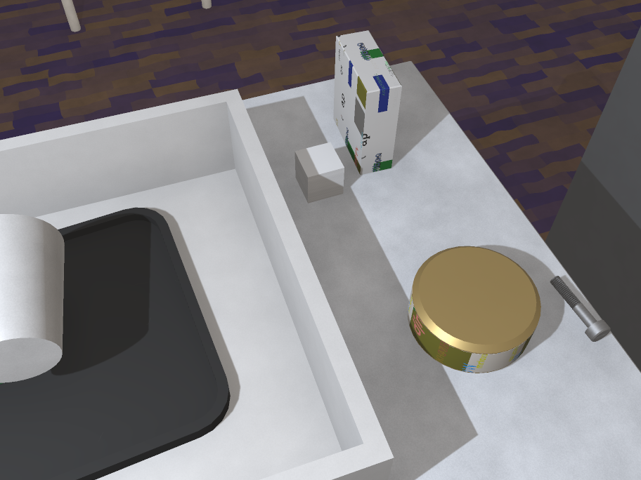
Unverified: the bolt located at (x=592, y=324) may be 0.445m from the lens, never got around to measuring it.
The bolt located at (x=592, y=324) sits 0.451m from the camera.
